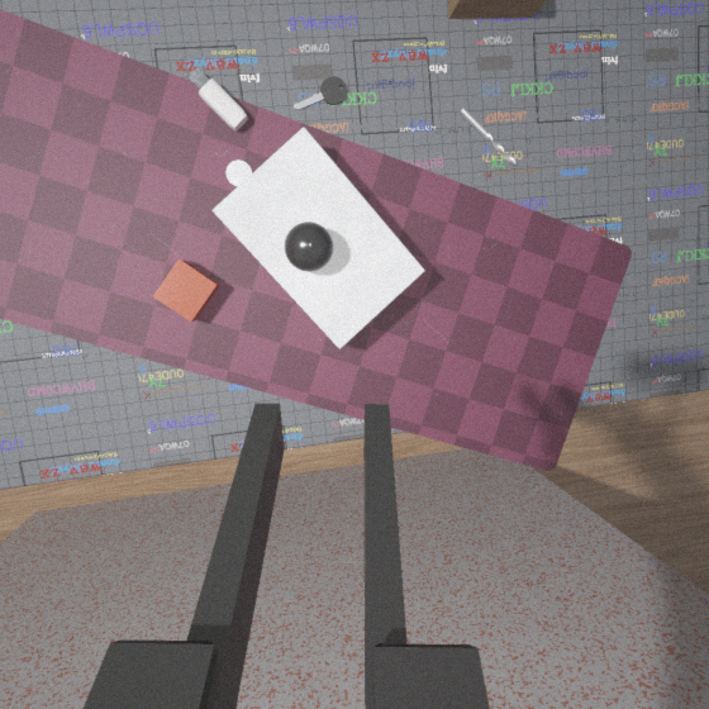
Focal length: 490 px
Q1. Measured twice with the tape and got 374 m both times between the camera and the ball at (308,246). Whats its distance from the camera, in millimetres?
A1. Roughly 374 millimetres. The 374 m figure must have the wrong number or unit.

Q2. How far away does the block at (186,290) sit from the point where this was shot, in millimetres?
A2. 430 millimetres

